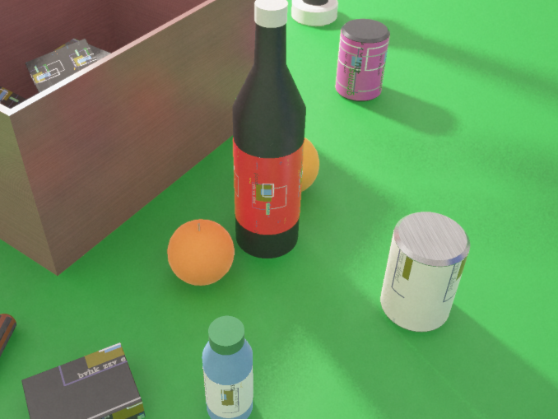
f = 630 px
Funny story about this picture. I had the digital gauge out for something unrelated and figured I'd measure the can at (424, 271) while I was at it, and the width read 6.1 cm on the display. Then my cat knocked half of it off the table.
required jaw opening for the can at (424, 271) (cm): 6.1
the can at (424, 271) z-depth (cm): 51.5
